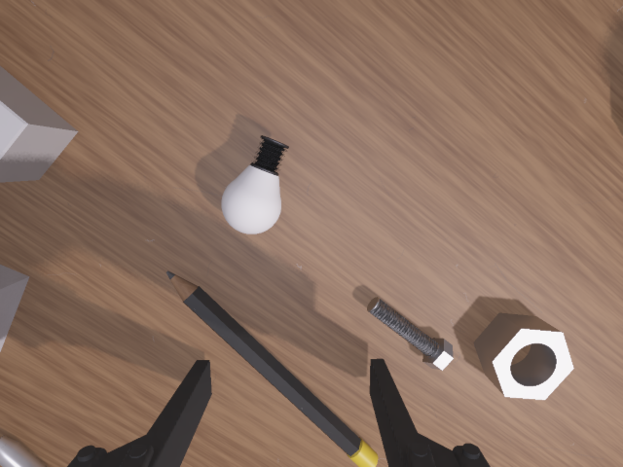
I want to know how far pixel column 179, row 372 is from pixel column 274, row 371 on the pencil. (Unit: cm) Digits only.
4.5

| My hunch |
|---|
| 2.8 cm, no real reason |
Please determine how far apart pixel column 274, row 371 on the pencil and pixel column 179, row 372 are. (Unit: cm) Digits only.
4.5

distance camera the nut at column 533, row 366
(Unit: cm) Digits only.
16.6

